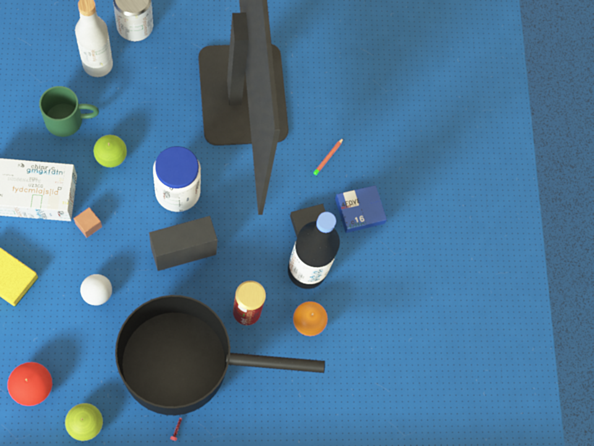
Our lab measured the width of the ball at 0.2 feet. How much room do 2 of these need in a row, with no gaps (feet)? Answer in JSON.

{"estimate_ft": 0.4}

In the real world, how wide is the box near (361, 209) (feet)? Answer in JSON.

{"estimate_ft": 0.3}

